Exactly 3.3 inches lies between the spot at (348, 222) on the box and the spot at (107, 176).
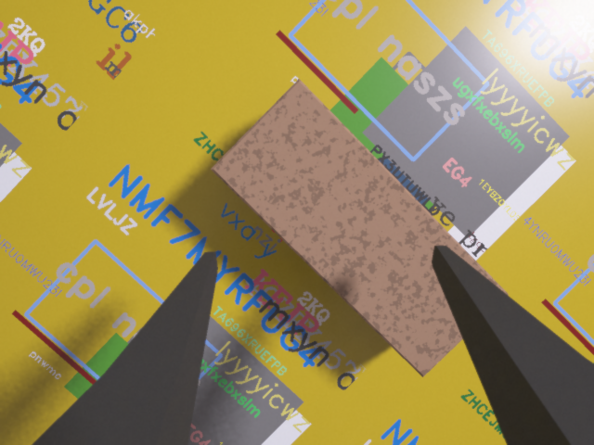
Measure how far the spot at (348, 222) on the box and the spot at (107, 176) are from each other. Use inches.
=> 3.3 inches
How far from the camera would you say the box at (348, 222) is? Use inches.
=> 4.7 inches
